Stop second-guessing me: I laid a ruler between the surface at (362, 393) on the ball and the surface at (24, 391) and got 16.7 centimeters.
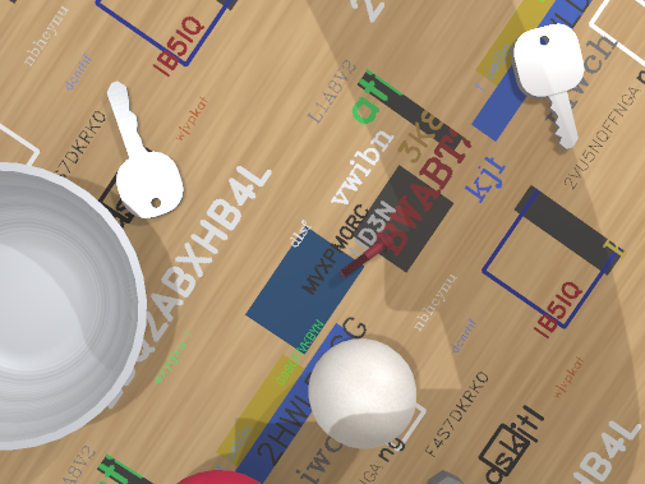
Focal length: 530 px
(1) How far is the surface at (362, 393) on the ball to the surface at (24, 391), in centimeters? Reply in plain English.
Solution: The surface at (362, 393) on the ball and the surface at (24, 391) are 16.7 centimeters apart.
